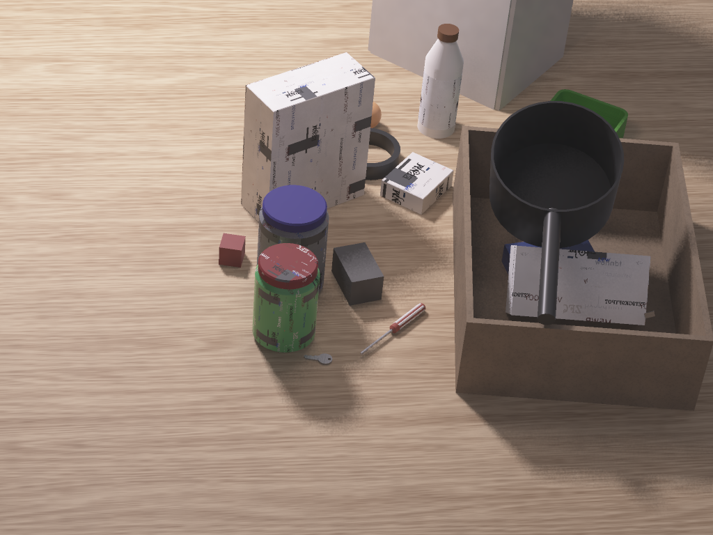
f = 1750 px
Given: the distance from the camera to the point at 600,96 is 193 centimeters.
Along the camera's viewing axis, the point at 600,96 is 193 centimeters out.
